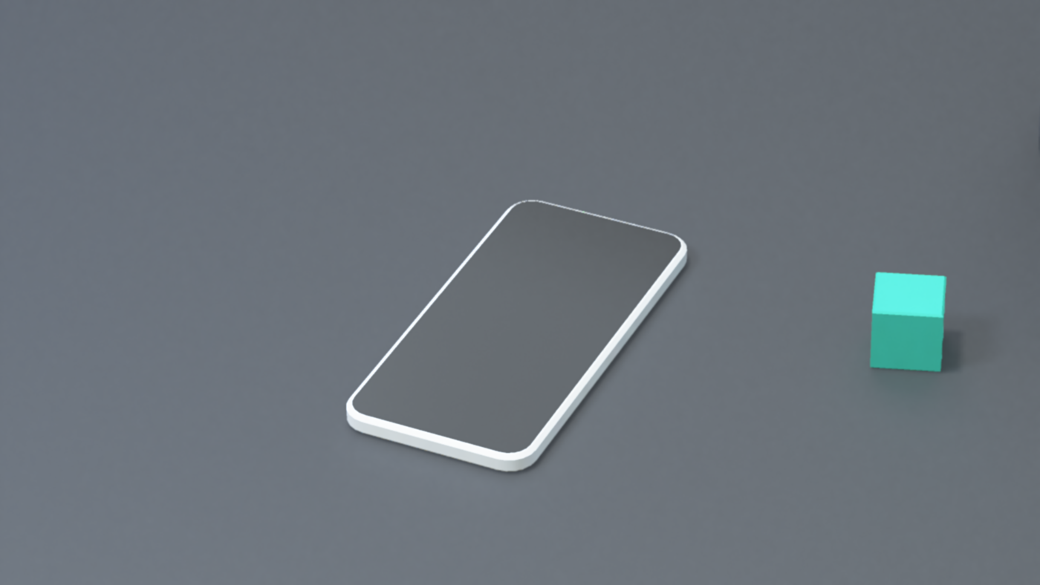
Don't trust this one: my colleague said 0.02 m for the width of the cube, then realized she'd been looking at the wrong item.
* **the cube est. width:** 0.03 m
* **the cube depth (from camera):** 1.57 m
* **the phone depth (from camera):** 1.59 m
